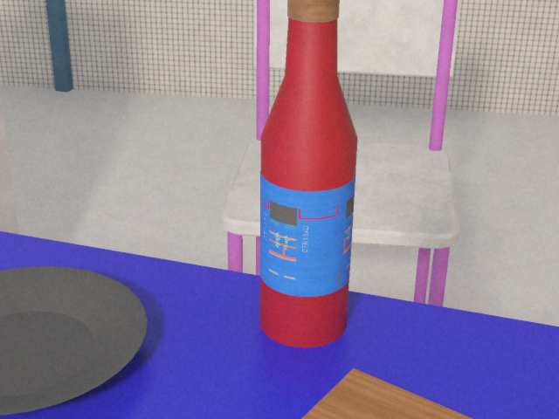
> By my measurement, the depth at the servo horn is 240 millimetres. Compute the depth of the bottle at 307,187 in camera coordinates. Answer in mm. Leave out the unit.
523
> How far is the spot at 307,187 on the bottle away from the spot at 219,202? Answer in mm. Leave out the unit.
2161
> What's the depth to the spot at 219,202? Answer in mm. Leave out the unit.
2675
